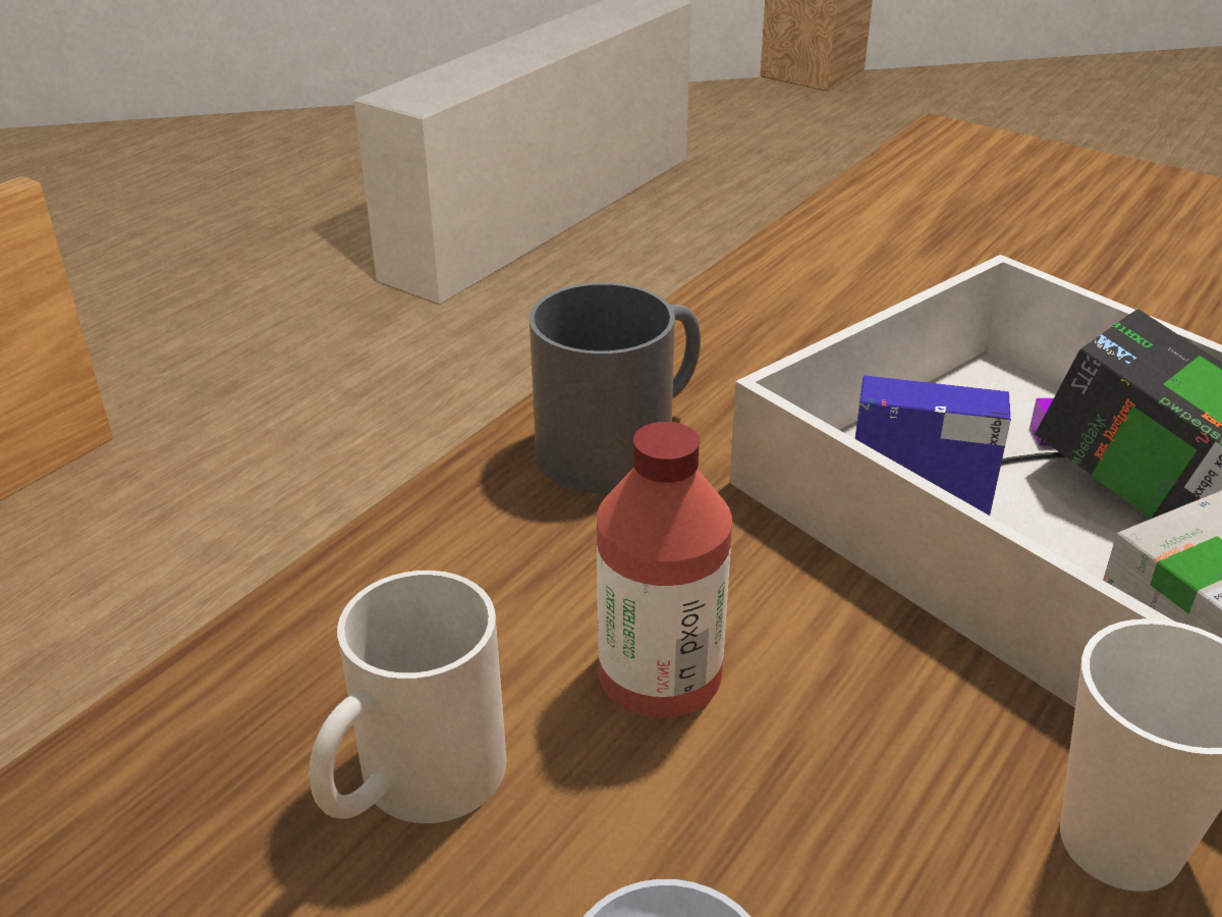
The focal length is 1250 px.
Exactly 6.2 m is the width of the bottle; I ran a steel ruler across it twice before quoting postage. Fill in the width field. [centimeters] About 6.2 centimeters, going by the photo. Is 6.2 m a typo?
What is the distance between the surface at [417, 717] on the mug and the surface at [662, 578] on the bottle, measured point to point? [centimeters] That's roughly 12.6 centimeters.
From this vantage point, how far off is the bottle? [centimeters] I'd estimate 57.2 centimeters.
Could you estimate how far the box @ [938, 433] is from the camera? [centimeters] That's 70.9 centimeters.
